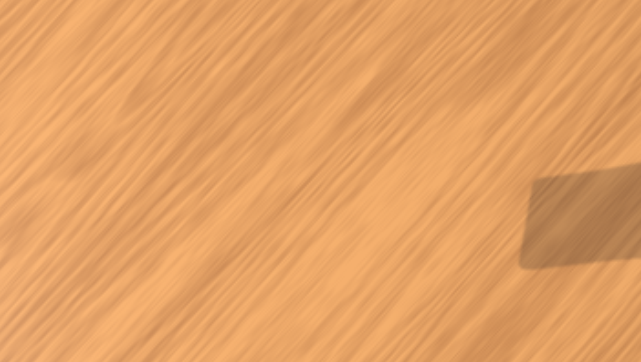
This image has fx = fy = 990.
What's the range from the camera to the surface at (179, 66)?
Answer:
25.7 cm
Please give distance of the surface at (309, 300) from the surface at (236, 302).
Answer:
1.9 cm
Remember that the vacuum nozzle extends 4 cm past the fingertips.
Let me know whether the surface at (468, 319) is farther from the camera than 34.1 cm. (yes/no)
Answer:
no
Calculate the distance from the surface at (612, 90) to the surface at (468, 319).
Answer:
7.2 cm
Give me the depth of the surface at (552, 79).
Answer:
26.3 cm
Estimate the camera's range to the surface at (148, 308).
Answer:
25.7 cm
